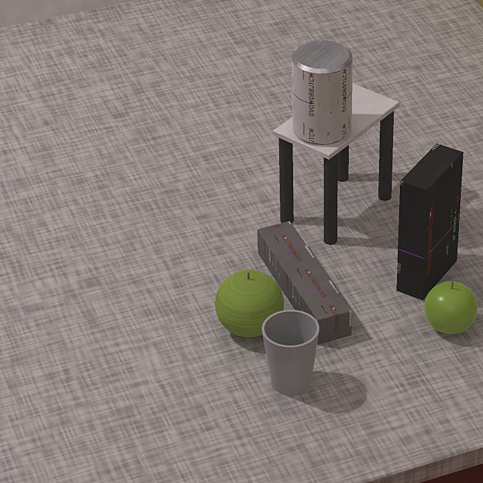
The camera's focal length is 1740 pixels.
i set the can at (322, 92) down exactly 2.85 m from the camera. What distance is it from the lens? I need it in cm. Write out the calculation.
Depth ≈ 285.0 cm (your figure)
There's nothing to calculate: the depth is 285.0 cm.
